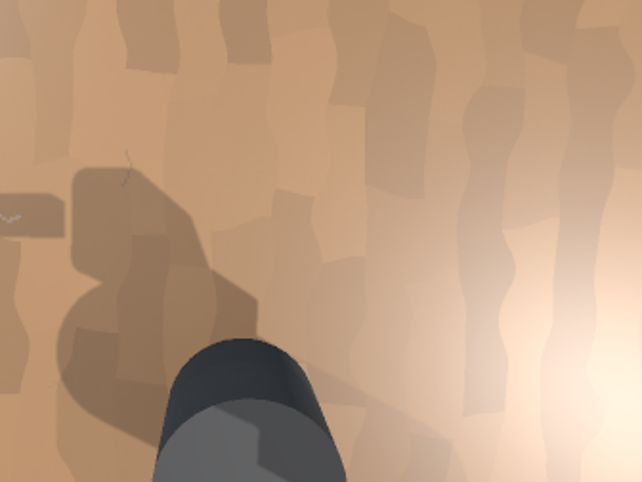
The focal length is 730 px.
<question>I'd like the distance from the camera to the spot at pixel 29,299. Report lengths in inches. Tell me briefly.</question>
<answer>The depth of the spot at pixel 29,299 is 6.8 inches.</answer>
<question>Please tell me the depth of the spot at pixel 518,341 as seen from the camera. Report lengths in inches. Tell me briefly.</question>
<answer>The range from the camera to the spot at pixel 518,341 is 7.6 inches.</answer>
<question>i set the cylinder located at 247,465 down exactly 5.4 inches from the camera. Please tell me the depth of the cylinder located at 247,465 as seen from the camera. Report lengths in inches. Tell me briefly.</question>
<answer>The cylinder located at 247,465 is at a depth of 5.4 inches.</answer>
